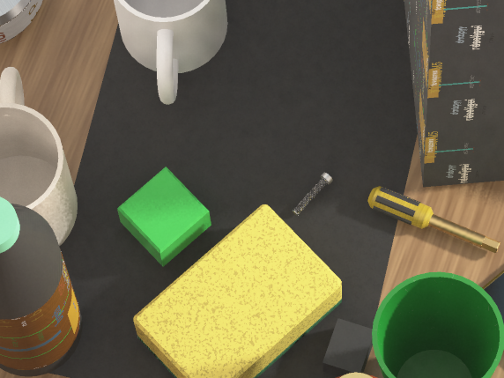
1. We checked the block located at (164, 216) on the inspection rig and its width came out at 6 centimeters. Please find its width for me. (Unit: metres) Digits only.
0.06
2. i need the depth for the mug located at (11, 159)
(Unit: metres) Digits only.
2.42
